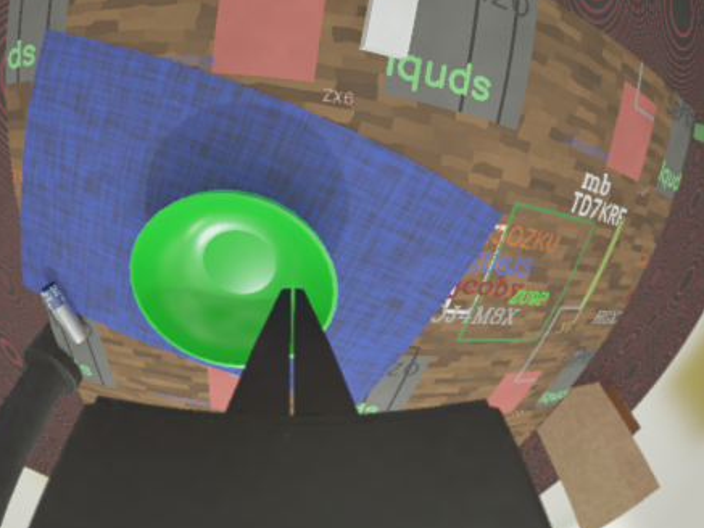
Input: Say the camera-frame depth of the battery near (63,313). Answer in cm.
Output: 25.2 centimetres
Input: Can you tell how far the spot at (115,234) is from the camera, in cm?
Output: 23.9 centimetres
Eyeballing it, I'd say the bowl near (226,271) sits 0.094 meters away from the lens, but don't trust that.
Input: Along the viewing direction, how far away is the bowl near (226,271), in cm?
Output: 26.8 centimetres
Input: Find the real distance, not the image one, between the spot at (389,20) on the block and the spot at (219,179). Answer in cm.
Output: 16.5 centimetres
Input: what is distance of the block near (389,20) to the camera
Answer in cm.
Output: 17.6 centimetres
